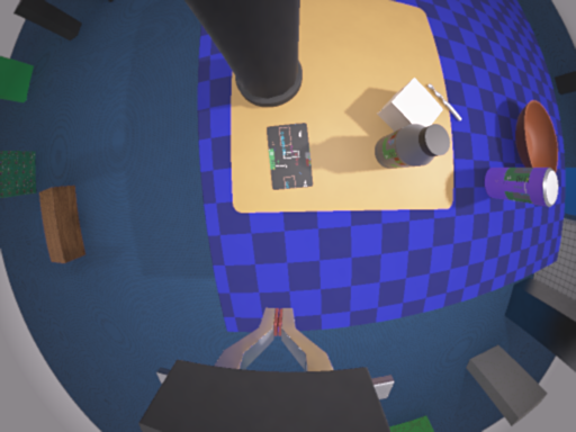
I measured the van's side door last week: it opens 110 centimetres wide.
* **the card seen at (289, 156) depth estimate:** 29 centimetres
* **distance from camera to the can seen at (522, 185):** 19 centimetres
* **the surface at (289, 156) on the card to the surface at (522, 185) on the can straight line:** 34 centimetres
